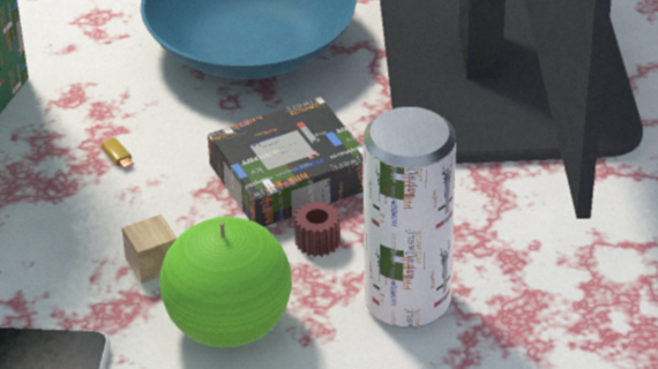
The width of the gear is 2.8 centimeters.
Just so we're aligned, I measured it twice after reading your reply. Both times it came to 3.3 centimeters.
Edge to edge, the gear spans 3.3 centimeters.
